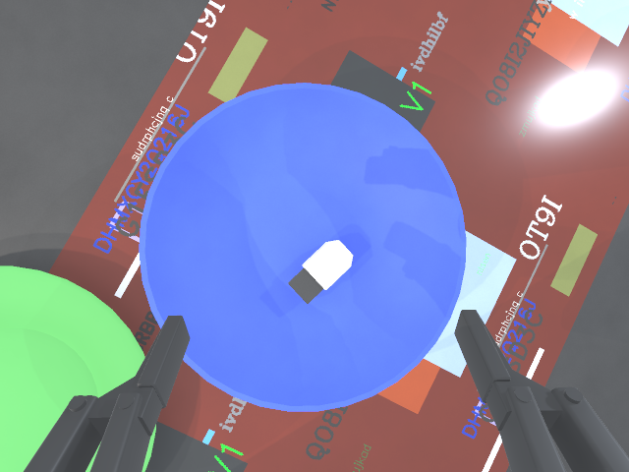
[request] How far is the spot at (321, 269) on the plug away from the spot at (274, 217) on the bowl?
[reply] 4.5 cm
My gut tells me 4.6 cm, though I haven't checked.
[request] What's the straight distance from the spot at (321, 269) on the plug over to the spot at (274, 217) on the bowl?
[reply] 4.5 cm
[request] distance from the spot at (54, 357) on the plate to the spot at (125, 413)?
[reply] 14.5 cm
